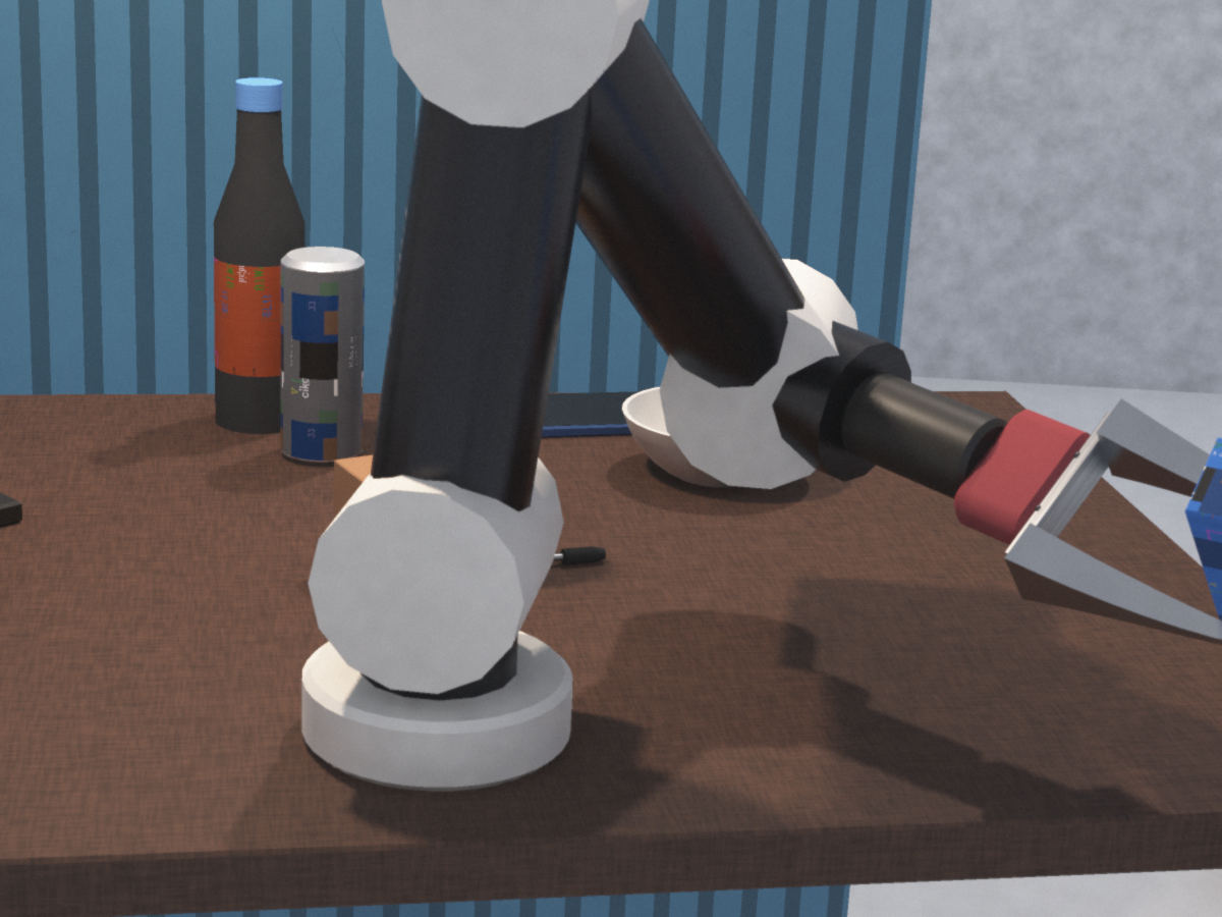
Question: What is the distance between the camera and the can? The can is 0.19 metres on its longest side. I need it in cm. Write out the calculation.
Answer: True span = 19.0 cm (given)
Edges: (321, 465), (323, 247)
Span in pixels = √((323 - 321)² + (465 - 247)²) = 218 px
Focal length ≈ 2250 px
Depth = focal length · true span / span in pixels = 2250 · 19.0 / 218 = 196.1 cm
